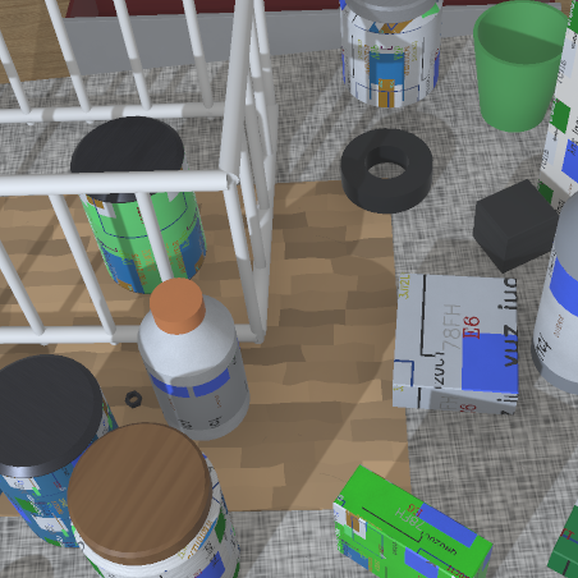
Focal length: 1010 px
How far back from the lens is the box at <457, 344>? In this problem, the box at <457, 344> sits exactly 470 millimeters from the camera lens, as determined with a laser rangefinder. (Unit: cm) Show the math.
Depth ~ 47.0 cm (as stated)
Answer: 47.0 cm
